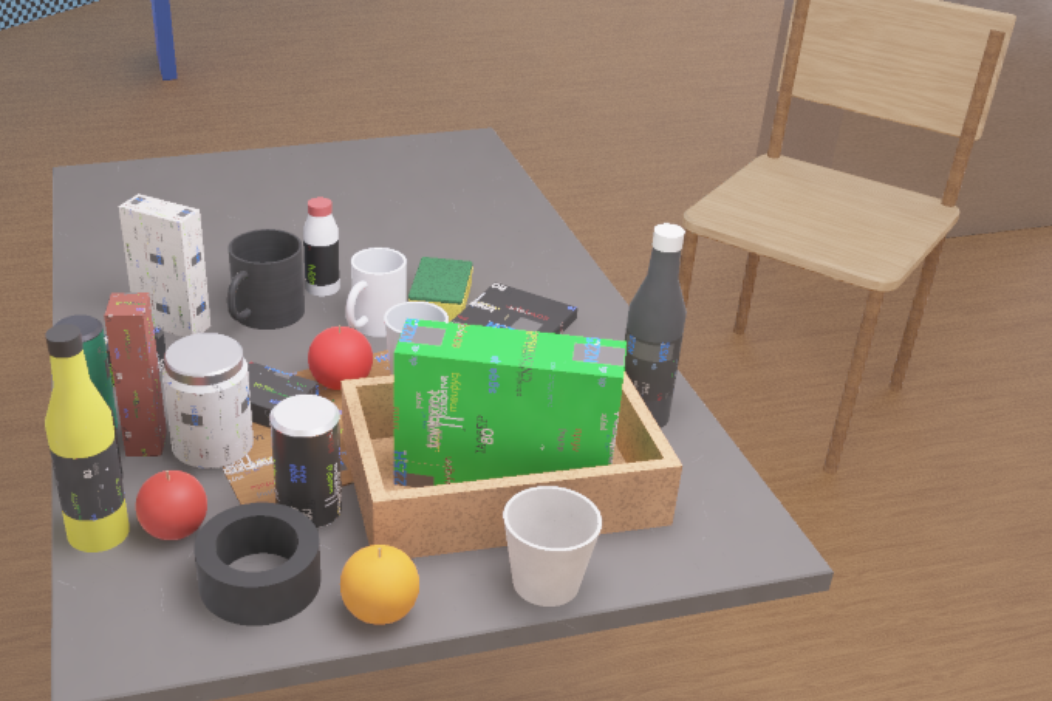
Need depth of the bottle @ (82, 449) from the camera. Maybe 108.4 centimetres.
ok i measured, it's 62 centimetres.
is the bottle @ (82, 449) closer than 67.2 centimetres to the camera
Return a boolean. true
